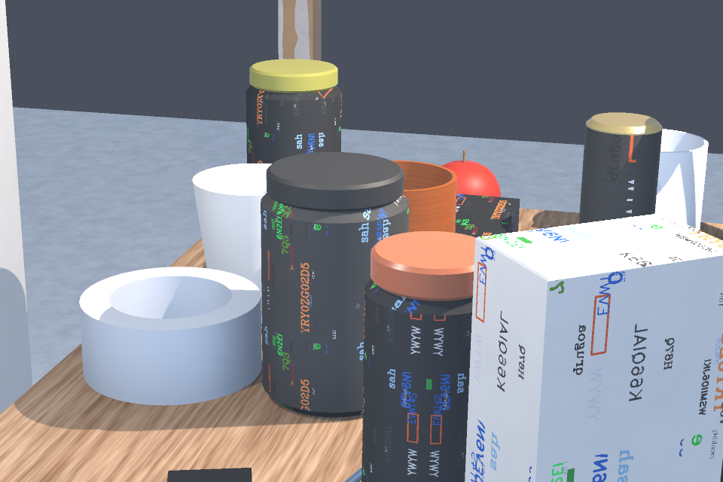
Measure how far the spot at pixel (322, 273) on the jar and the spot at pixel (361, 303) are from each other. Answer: Roughly 1.1 inches.
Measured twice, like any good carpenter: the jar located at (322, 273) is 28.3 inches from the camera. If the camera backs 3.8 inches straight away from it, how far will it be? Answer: Going by the figure you gave, it's 32.1 inches.
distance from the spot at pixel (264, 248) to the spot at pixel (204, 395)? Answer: I get 3.9 inches.
